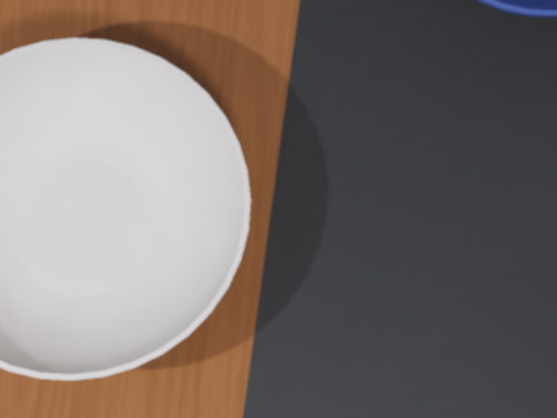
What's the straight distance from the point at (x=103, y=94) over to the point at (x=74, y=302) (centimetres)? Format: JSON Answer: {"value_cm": 12}
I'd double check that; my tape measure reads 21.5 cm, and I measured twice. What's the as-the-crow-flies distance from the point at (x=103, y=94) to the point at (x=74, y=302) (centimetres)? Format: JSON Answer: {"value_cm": 21.5}
